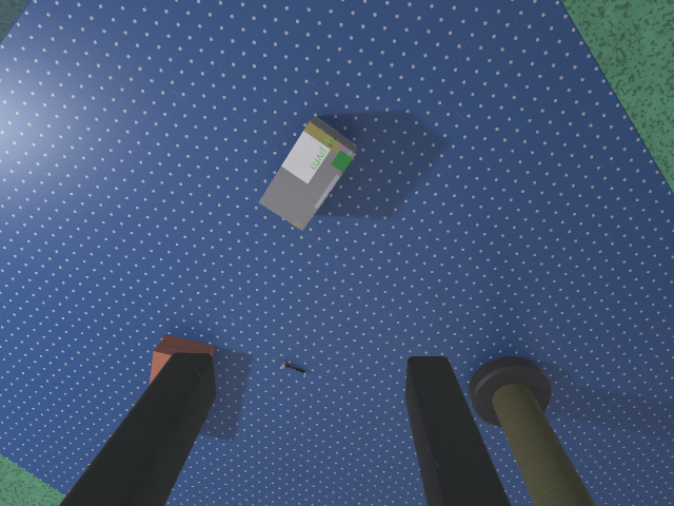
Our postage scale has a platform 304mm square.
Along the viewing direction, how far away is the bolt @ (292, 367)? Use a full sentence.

The depth of the bolt @ (292, 367) is 481mm.

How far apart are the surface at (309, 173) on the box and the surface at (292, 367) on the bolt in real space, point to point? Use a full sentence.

Between the surface at (309, 173) on the box and the surface at (292, 367) on the bolt, the distance is 243mm.

